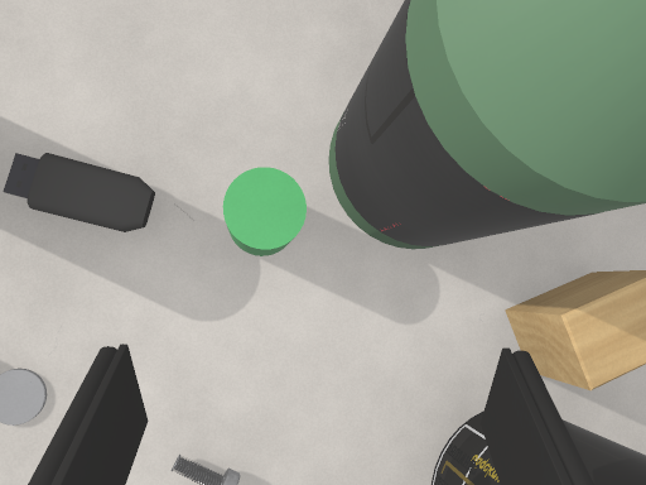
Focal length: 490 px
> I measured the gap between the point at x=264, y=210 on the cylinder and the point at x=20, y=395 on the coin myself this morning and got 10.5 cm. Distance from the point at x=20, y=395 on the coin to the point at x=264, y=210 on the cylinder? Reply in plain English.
From what you told me, 10.5 cm.
